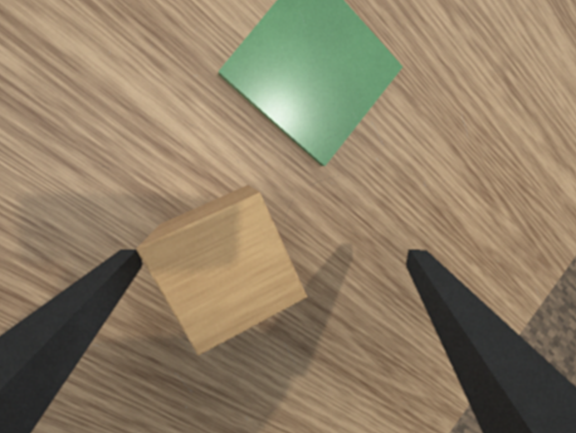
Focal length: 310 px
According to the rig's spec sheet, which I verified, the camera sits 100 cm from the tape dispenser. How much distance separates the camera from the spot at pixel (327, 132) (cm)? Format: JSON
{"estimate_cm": 15.2}
